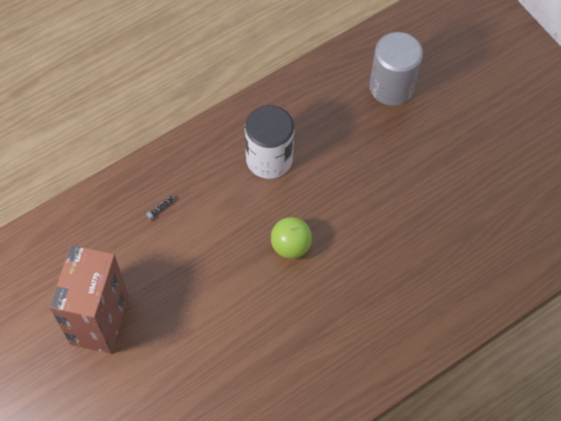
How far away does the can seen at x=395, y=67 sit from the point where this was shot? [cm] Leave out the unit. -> 160
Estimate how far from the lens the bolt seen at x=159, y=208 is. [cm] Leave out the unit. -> 160
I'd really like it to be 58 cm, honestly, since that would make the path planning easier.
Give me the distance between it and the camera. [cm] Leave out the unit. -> 160
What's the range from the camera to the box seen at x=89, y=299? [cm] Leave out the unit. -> 137
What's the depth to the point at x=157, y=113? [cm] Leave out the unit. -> 239
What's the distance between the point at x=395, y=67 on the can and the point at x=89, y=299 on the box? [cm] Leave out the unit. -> 59
